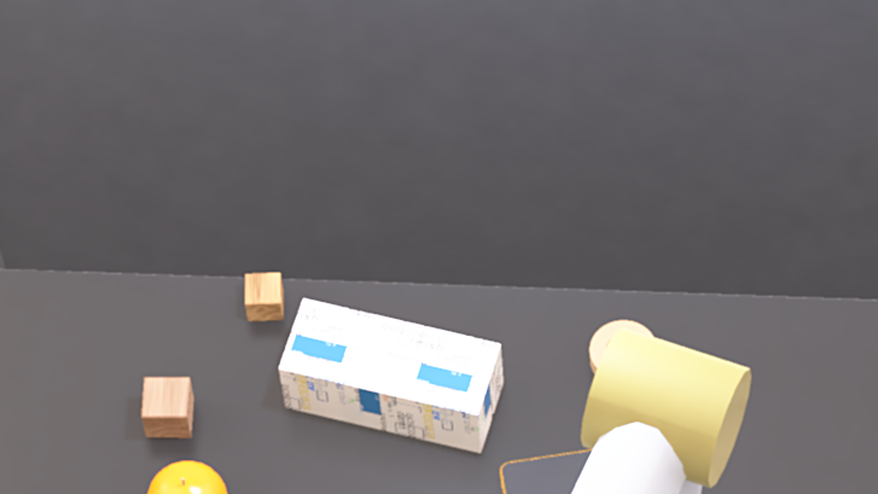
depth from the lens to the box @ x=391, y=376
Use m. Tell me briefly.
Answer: It's roughly 3.81 meters from the lens.
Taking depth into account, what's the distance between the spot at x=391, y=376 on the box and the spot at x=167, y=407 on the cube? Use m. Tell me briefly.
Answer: Around 0.21 meters, point to point.
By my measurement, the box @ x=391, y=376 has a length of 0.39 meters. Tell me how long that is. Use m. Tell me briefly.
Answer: Based on your figure, 0.39 meters.
